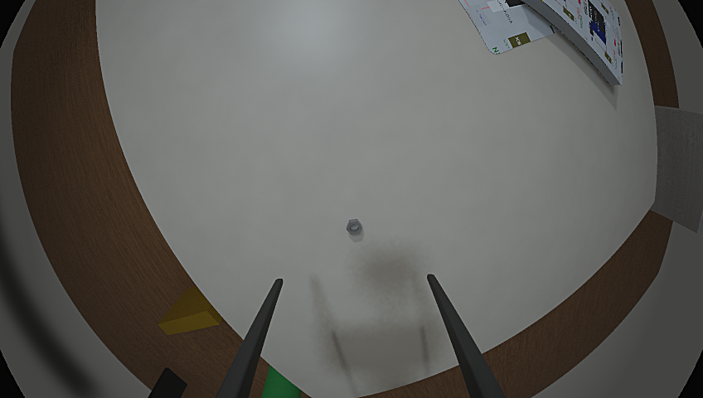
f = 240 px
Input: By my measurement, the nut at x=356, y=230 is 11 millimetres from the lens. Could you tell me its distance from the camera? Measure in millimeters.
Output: That 11 millimetres doesn't fit this picture. I'd estimate 221 millimetres.
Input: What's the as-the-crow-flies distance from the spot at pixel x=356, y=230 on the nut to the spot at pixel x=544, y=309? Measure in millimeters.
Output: My estimate is 367 millimetres.
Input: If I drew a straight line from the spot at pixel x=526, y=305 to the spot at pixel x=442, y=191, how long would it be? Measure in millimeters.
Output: Approximately 256 millimetres.
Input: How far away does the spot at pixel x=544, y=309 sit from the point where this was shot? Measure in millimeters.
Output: The spot at pixel x=544, y=309 sits about 281 millimetres away.
